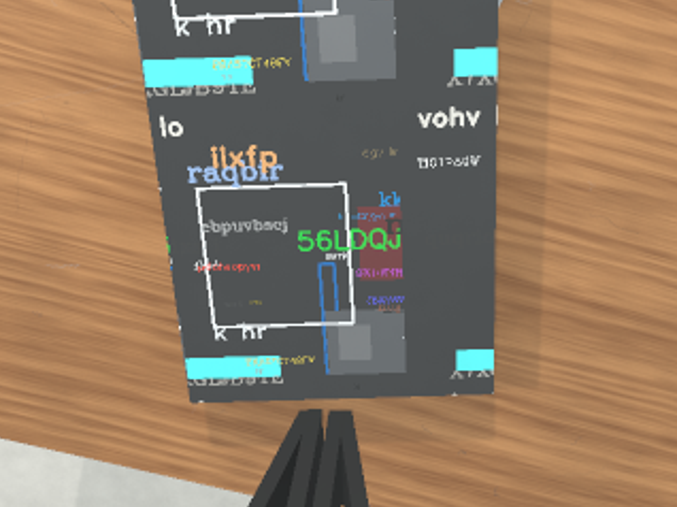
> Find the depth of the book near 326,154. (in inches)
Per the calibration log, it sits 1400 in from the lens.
I think there's been a mix-up: it looks like 13.3 in, not 1400 in.
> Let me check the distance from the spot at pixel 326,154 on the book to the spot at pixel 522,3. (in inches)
Around 3.9 in.
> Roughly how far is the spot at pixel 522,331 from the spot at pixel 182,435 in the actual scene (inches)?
Around 6.8 in.
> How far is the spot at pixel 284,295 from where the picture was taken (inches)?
Around 14.4 in.
